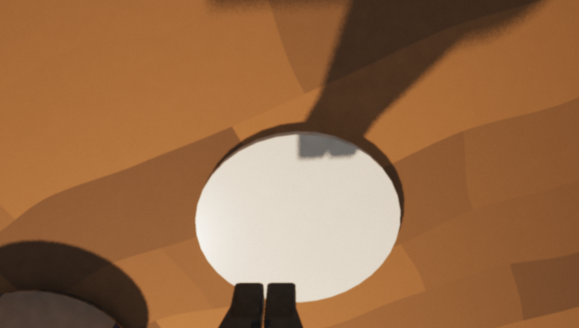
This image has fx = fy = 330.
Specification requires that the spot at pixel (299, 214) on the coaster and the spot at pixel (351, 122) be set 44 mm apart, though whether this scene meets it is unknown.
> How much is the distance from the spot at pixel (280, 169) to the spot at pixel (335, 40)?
Approx. 56 mm
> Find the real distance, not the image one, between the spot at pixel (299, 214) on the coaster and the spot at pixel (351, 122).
Approx. 49 mm
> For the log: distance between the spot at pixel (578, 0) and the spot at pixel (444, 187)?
Approx. 85 mm
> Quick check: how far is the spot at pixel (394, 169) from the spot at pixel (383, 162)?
Approx. 7 mm
